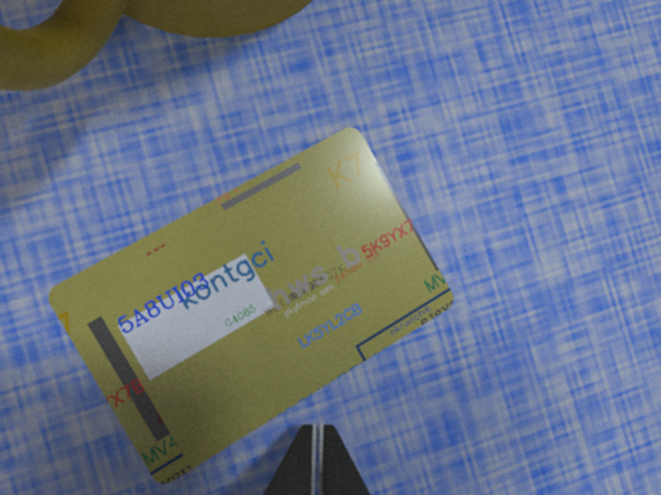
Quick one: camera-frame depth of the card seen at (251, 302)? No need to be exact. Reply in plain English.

Around 12 centimeters.

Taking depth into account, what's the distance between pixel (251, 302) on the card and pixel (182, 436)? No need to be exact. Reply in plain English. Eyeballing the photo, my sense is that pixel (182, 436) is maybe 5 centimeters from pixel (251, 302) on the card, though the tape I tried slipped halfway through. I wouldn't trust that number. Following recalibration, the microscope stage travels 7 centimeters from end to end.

Approximately 4 centimeters.

